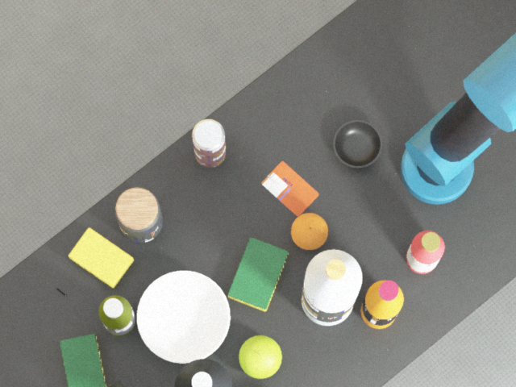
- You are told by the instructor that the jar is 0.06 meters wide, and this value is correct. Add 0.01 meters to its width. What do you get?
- It works out to 0.07 meters.
